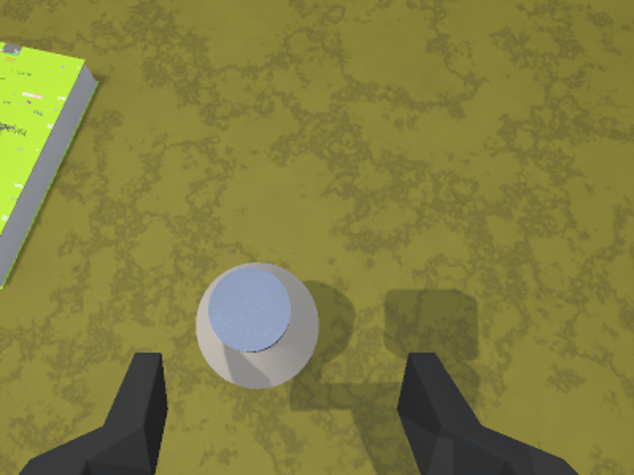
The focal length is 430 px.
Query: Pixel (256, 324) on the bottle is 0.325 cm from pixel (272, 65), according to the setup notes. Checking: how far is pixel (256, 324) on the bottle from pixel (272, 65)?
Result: I think there's been a mix-up: it looks like 0.325 meters, not 0.325 cm.
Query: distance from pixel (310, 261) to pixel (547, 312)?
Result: 0.183 meters
